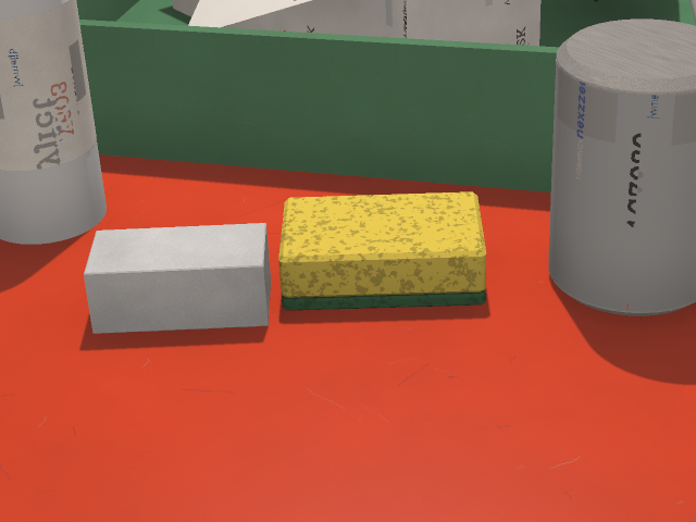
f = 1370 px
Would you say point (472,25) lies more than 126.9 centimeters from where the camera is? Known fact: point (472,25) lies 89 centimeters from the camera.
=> no
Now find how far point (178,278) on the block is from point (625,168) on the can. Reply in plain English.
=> The Euclidean distance from point (625,168) on the can to point (178,278) on the block measures 22.1 centimeters.
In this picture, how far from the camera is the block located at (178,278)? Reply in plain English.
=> The range from the camera to the block located at (178,278) is 67.2 centimeters.
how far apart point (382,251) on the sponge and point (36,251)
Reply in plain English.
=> The distance from point (382,251) on the sponge to point (36,251) is 20.6 centimeters.
